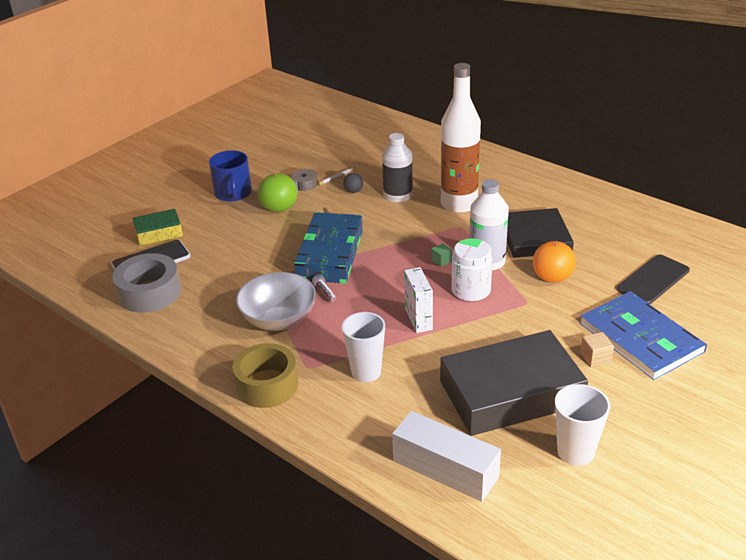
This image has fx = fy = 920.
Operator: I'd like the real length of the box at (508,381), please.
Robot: 0.2 m
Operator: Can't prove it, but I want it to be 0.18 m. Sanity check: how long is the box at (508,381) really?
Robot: 0.2 m
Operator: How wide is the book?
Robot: 0.17 m
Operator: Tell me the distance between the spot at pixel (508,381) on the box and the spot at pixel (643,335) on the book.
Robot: 0.28 m
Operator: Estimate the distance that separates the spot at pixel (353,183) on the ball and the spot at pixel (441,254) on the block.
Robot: 0.31 m
